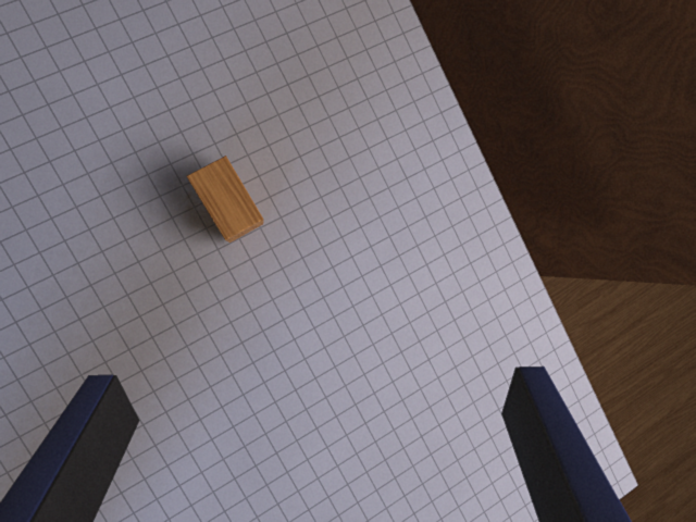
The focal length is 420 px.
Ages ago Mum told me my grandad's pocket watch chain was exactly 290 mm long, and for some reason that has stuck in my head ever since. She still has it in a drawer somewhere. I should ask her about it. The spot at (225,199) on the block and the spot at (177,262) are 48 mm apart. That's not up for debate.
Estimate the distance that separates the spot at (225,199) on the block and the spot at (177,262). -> 48 mm
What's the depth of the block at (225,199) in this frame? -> 183 mm
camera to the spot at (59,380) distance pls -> 197 mm
